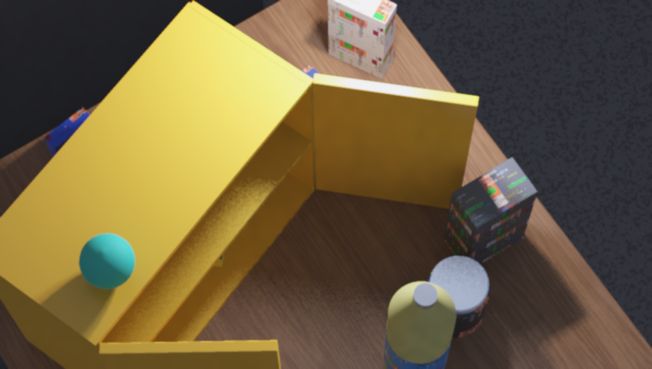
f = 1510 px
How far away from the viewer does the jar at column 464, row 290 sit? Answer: approx. 209 cm
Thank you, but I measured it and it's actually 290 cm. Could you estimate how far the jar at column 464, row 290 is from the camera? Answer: 290 cm
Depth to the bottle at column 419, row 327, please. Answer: approx. 266 cm
